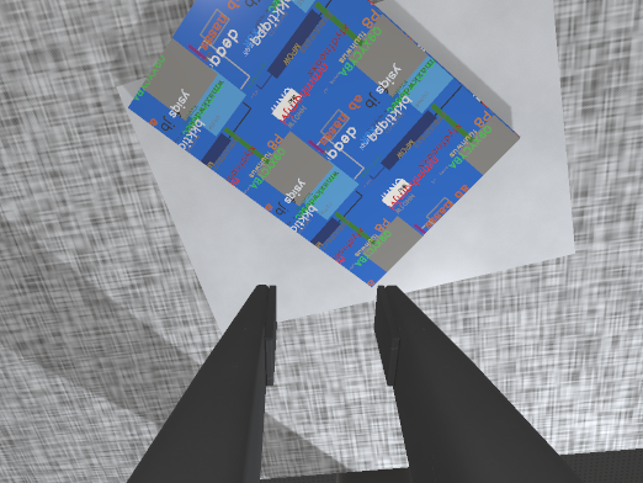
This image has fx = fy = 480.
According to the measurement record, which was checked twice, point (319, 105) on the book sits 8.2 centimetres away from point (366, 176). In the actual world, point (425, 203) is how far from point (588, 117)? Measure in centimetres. The Euclidean distance from point (425, 203) to point (588, 117) measures 17.2 centimetres.
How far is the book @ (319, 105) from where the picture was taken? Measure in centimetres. The distance between the lens and the book @ (319, 105) is 43.5 centimetres.
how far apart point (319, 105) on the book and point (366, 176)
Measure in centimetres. A straight line from point (319, 105) on the book to point (366, 176) would be 8.2 centimetres long.
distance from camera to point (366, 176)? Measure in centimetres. The distance from the camera to point (366, 176) is 46.5 centimetres.
